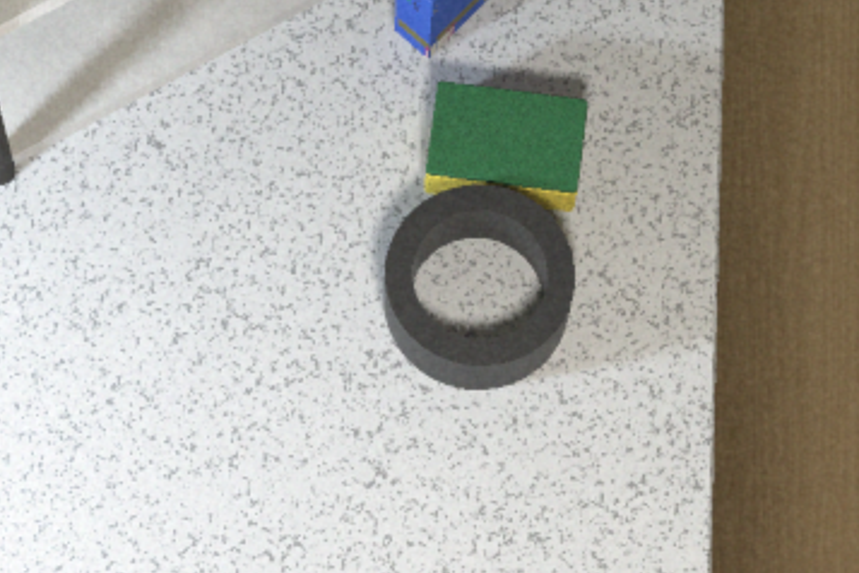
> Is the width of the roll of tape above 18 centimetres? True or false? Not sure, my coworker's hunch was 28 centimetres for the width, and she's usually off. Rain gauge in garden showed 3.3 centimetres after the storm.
false
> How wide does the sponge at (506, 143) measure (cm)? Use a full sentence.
For the sponge at (506, 143), the width is 6 centimetres.
